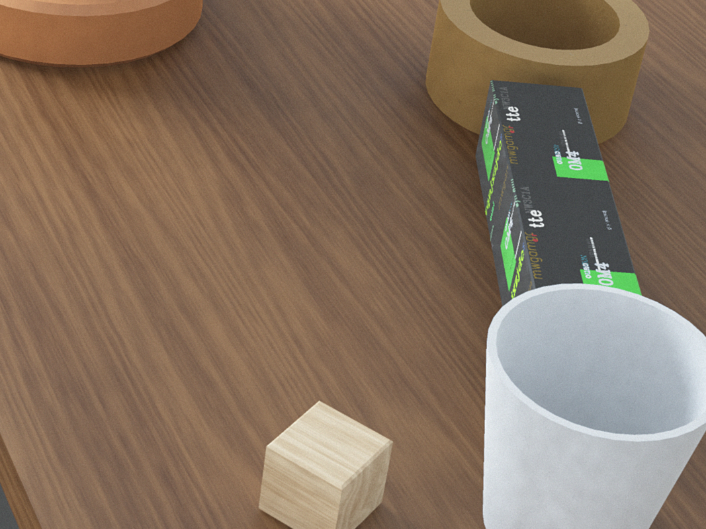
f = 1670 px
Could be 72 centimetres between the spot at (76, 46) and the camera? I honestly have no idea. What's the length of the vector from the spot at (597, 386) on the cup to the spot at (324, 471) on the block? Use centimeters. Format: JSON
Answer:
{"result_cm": 11}
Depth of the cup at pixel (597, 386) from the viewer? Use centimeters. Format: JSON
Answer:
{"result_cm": 61.4}
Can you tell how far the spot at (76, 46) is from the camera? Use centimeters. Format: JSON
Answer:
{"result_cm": 81.5}
